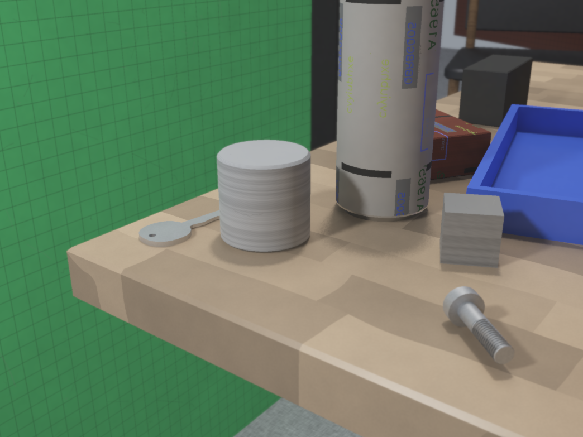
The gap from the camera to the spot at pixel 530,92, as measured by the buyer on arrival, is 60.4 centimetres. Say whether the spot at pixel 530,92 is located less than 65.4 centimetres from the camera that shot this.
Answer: Yep
